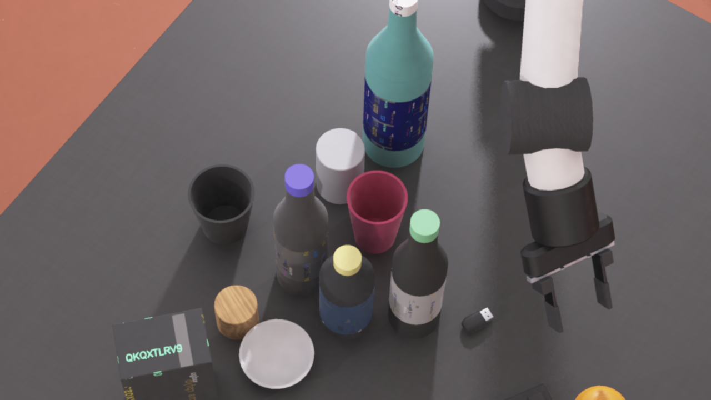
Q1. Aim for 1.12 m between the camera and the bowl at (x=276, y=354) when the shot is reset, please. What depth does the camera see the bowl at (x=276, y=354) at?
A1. 1.75 m

